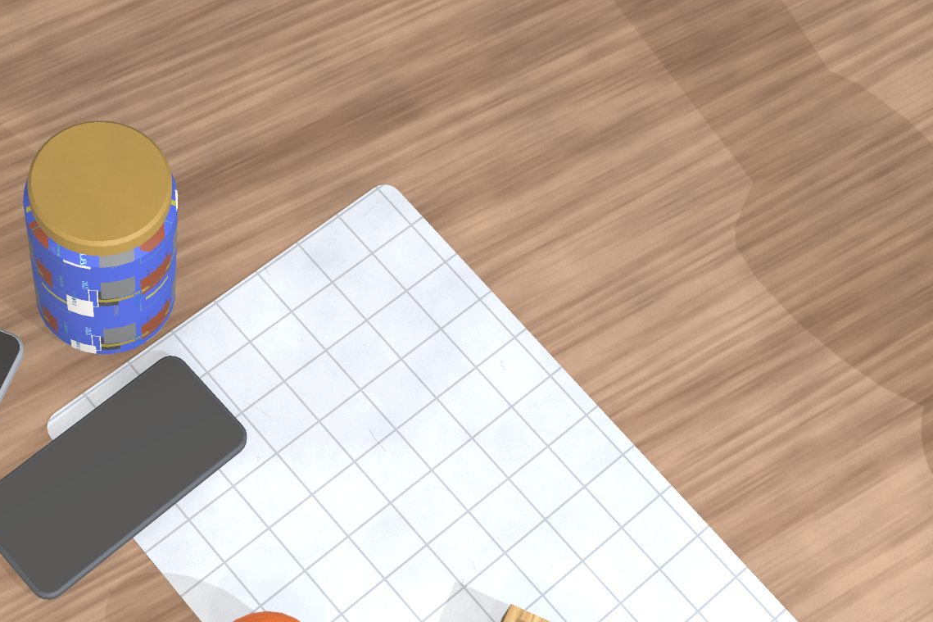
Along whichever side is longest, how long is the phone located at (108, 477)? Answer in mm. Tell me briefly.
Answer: About 147 millimetres, I think.
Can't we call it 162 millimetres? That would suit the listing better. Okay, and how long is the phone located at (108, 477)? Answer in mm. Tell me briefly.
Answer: It's about 147 millimetres long.
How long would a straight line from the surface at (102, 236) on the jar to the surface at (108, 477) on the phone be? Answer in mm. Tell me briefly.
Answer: Around 156 millimetres.
